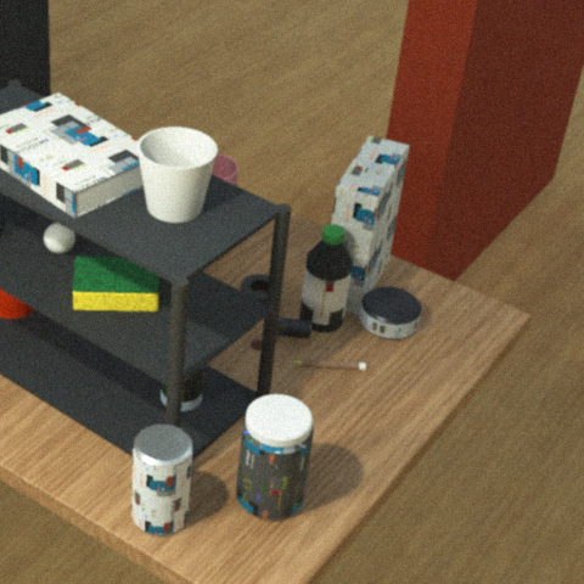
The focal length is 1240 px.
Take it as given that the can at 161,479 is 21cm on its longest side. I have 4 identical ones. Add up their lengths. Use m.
0.84 meters.
